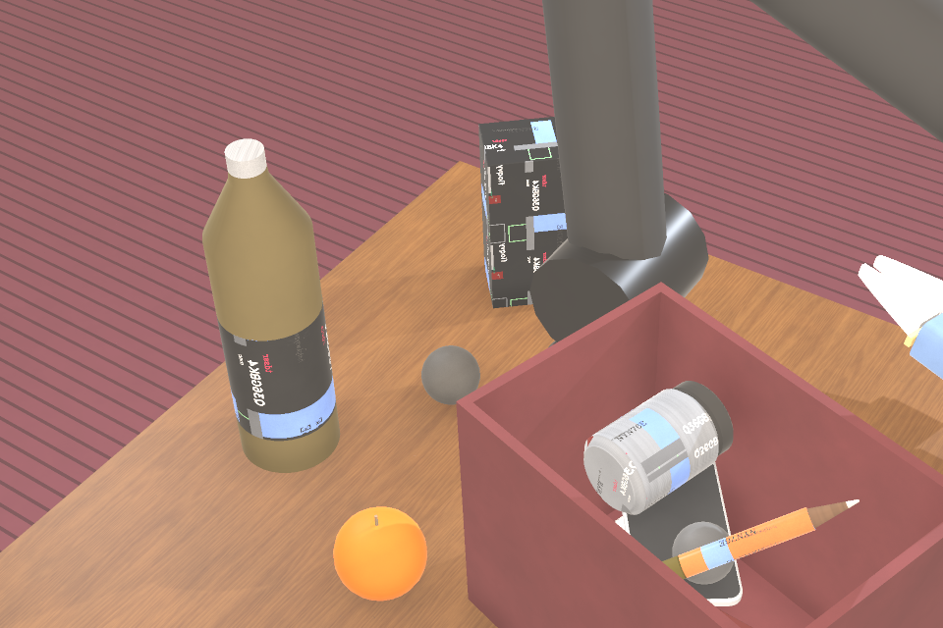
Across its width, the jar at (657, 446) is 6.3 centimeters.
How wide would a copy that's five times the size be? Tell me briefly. That comes to 31.5 centimeters.
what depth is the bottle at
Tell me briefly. 124.1 centimeters.
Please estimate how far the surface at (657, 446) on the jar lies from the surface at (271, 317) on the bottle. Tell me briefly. 33.9 centimeters
